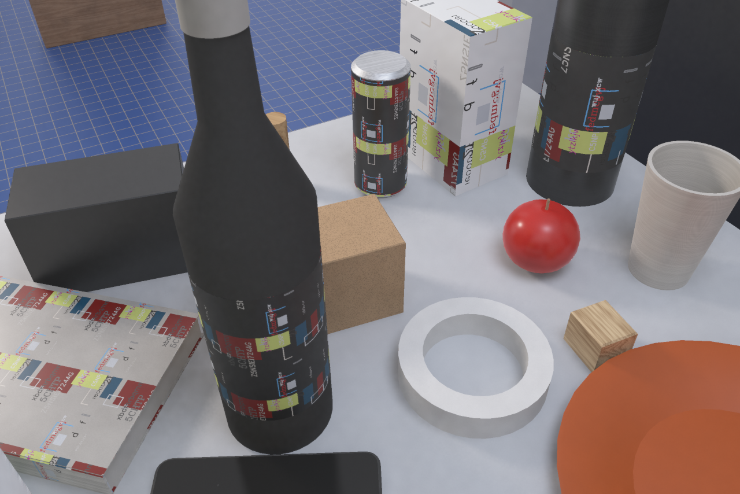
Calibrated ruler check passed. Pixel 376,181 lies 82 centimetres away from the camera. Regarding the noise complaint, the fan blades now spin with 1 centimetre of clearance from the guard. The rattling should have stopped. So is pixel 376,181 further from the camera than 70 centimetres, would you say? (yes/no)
Yes.
